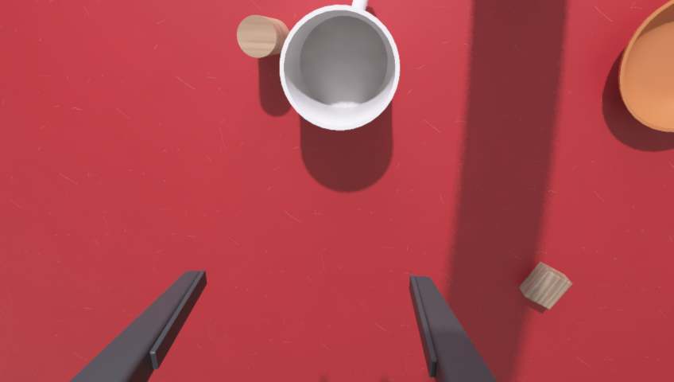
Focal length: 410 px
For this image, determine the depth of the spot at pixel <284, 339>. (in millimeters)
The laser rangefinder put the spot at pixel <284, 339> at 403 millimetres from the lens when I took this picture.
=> 403 millimetres
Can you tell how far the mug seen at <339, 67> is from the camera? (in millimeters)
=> about 309 millimetres
